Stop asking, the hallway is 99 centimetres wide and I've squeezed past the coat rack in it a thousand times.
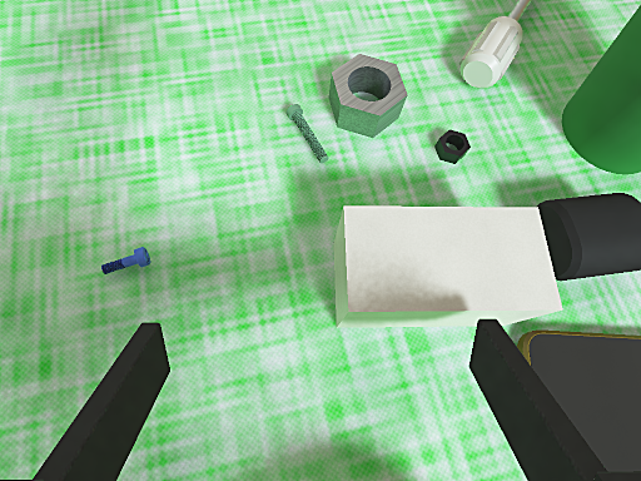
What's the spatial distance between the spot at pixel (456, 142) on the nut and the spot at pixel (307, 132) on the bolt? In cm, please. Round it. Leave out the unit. 9
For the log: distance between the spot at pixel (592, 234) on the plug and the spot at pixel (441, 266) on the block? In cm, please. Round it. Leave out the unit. 8
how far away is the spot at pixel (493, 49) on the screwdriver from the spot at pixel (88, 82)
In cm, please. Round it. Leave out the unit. 24
